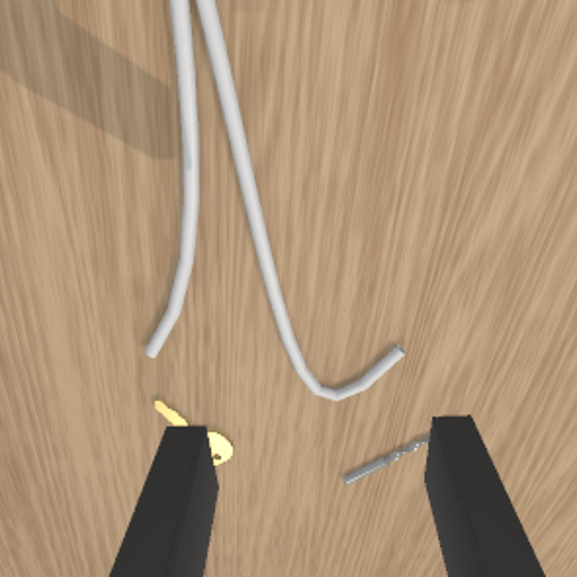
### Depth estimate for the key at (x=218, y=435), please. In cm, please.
23cm

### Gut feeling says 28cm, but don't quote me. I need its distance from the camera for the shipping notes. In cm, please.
23cm

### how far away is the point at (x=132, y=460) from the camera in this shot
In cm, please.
24cm

